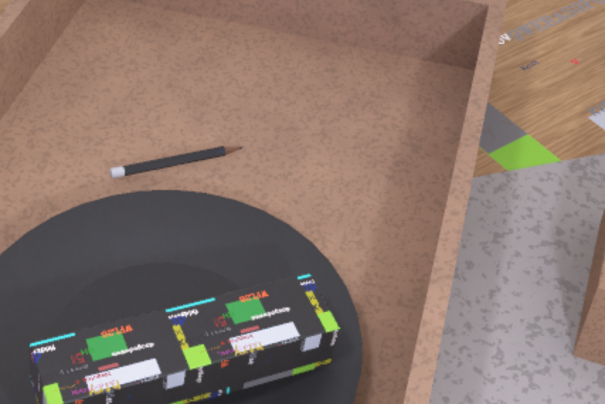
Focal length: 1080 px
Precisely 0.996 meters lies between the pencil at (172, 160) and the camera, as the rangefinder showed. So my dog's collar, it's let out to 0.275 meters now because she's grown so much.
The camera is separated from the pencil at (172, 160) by 0.996 meters.
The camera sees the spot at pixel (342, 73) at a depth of 1.113 meters.
